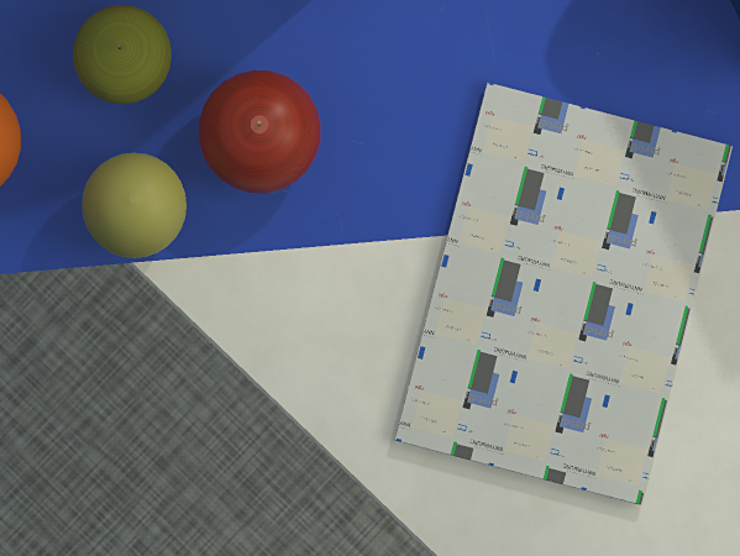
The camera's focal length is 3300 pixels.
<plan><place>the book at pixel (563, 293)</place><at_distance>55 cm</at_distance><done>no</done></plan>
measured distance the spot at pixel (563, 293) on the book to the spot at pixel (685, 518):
16 cm
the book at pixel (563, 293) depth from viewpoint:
212 cm
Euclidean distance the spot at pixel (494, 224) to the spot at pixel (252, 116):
18 cm
